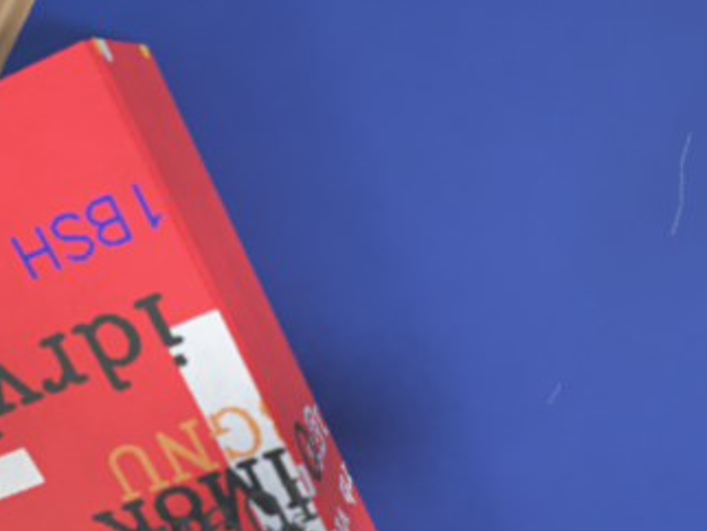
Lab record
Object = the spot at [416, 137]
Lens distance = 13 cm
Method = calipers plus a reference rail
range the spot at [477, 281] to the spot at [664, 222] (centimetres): 3.3
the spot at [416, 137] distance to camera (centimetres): 13
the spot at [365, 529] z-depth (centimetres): 14
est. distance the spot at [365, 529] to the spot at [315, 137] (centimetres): 7.3
